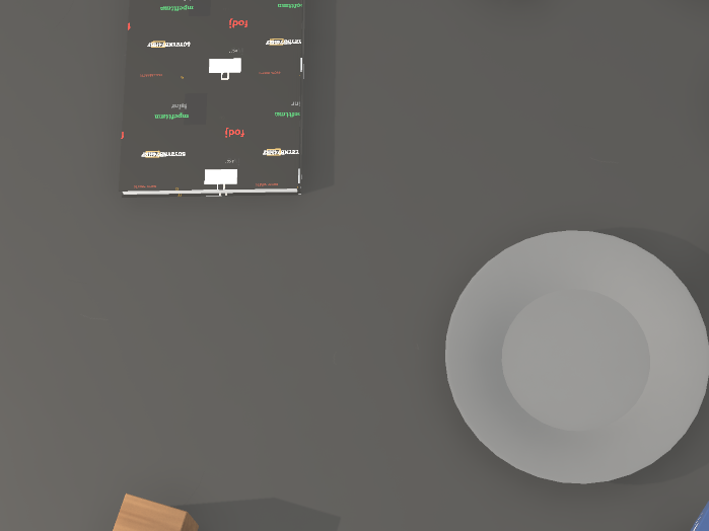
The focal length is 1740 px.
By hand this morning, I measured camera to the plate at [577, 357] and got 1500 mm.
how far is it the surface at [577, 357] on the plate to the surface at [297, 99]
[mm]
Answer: It comes to 345 mm.
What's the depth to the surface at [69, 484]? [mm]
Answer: Depth: 1498 mm.
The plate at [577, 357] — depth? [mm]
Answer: That's 1500 mm.
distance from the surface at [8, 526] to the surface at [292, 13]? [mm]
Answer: I get 528 mm.
